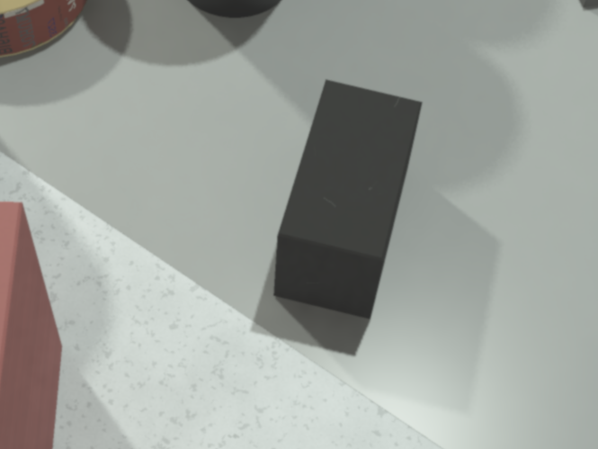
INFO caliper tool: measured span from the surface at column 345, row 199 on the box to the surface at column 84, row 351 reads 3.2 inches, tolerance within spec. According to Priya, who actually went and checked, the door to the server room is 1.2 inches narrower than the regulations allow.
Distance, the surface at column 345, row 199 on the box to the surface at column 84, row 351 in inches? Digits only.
3.2
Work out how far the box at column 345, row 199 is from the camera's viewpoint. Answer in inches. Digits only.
12.1
